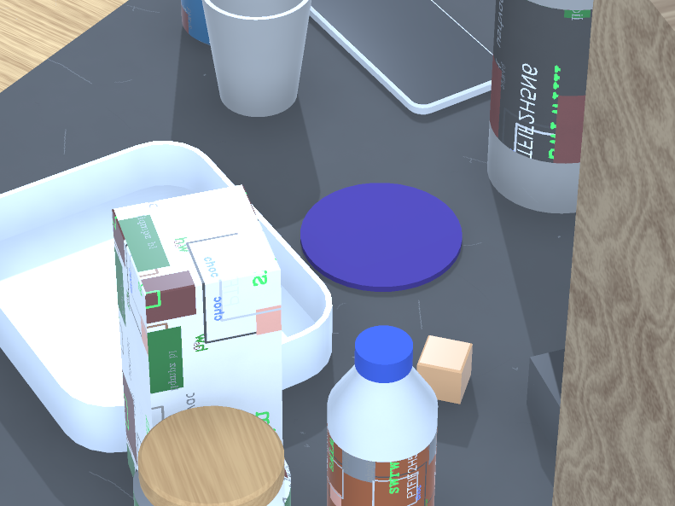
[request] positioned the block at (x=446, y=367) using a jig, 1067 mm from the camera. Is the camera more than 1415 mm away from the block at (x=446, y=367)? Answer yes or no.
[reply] No.
